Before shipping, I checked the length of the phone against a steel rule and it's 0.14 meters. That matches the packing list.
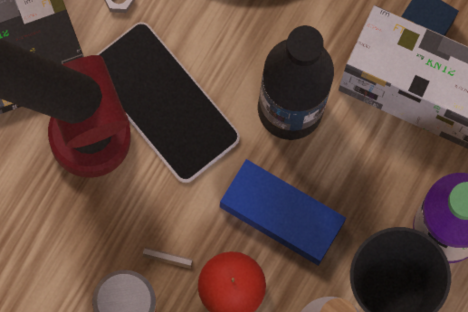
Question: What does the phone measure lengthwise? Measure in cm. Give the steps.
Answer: Real span ≈ 14.0 cm (from the question)
No estimate is needed, so the answer is 14.0 cm.
